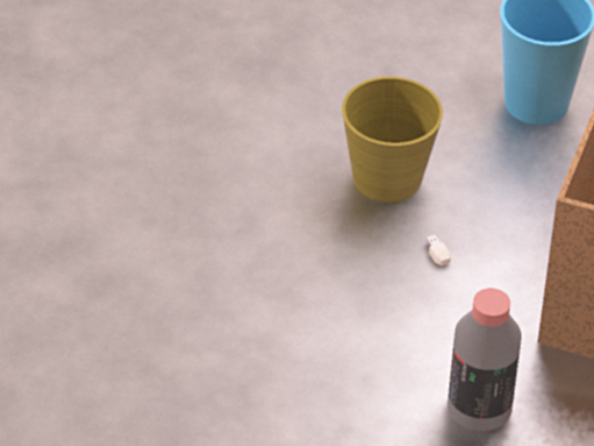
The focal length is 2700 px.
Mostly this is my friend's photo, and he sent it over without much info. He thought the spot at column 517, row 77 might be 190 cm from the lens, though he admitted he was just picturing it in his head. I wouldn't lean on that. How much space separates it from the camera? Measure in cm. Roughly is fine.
Close to 244 cm.

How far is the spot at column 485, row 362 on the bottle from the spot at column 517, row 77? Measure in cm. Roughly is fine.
37 cm or so.

